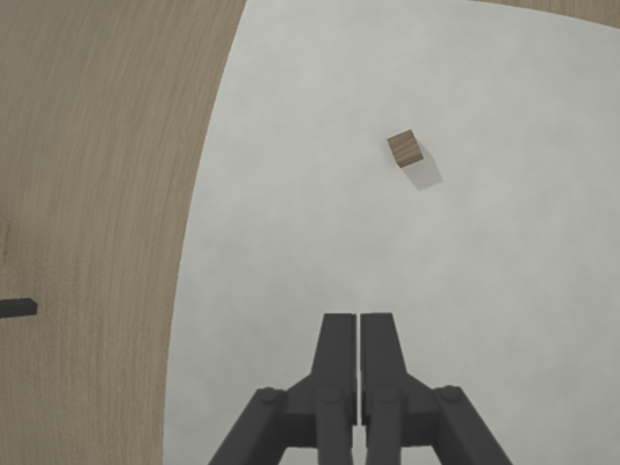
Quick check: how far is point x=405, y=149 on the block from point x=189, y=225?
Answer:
25.1 centimetres
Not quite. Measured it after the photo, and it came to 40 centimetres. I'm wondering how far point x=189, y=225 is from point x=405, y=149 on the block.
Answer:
40 centimetres
